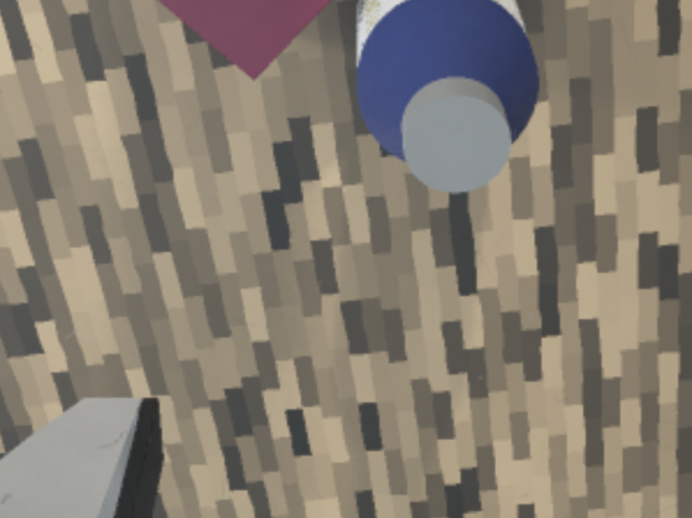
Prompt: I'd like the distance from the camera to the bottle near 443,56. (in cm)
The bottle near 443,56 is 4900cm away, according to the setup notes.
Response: About 34cm, going by the photo. Is 4900cm a typo?

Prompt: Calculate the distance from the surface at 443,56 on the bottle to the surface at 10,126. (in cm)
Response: 21cm

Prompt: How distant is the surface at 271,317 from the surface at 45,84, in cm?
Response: Approximately 14cm.

